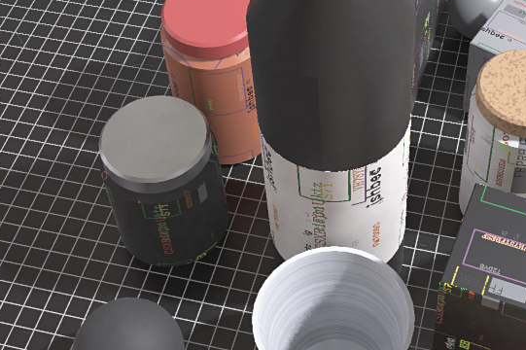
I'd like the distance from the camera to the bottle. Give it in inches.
20.3 in.
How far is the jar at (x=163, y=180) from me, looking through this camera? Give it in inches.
25.1 in.
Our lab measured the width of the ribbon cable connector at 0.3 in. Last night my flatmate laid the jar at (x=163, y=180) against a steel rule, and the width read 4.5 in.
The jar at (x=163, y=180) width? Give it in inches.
4.5 in.
